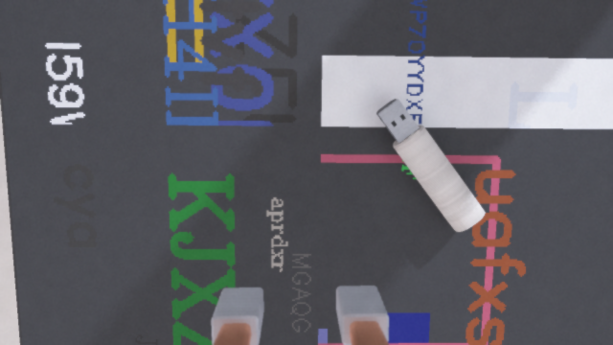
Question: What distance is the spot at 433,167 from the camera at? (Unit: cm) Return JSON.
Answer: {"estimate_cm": 16.6}

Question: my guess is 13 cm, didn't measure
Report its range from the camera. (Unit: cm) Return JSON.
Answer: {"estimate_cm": 16.6}

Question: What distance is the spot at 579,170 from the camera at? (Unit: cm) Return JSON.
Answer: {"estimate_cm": 17.9}

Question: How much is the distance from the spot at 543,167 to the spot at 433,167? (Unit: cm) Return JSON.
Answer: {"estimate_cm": 4.3}

